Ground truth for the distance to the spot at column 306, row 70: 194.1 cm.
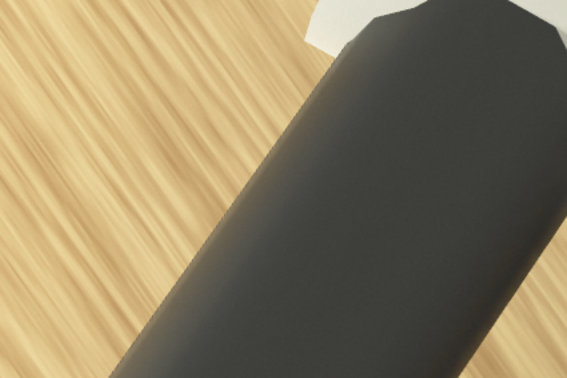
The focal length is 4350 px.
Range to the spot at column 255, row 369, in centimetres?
~126.1 cm
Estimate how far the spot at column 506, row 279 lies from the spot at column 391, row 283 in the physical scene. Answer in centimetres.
~4.7 cm
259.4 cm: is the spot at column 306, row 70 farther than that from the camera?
No
